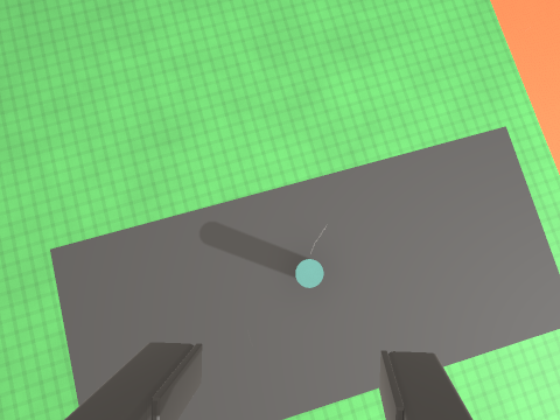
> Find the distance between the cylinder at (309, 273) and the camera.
32.2 centimetres.
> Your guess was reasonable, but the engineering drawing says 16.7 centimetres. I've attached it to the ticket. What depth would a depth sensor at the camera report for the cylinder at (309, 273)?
16.7 centimetres.
